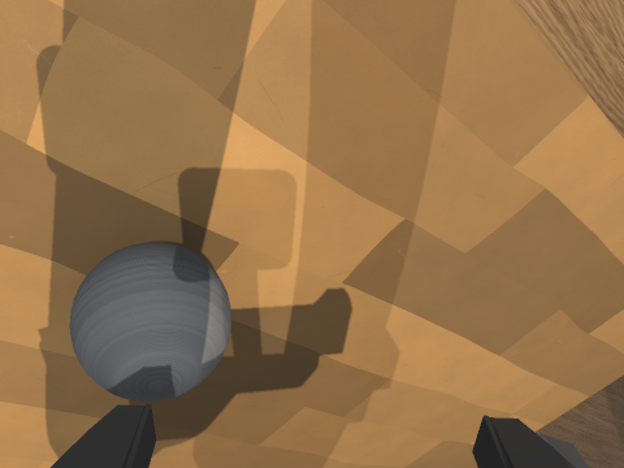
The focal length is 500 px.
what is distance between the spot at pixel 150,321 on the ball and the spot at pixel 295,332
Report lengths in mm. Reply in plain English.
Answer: The spot at pixel 150,321 on the ball and the spot at pixel 295,332 are 134 mm apart.
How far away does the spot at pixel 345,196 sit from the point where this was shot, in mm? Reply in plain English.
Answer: The camera is separated from the spot at pixel 345,196 by 240 mm.
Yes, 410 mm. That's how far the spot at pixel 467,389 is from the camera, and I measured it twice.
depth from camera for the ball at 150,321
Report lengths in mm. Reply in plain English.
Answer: The camera sees the ball at 150,321 at a depth of 176 mm.
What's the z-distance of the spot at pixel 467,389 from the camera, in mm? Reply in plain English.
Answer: The spot at pixel 467,389 has a depth from the camera of 410 mm.
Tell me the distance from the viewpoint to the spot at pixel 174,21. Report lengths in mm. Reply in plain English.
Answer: The range from the camera to the spot at pixel 174,21 is 166 mm.
